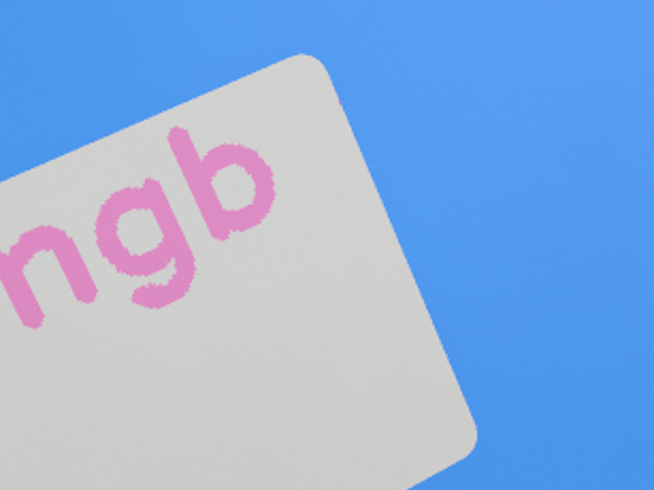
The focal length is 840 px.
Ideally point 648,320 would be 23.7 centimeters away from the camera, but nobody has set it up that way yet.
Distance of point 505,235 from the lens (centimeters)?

10.9 centimeters

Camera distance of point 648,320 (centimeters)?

11.5 centimeters

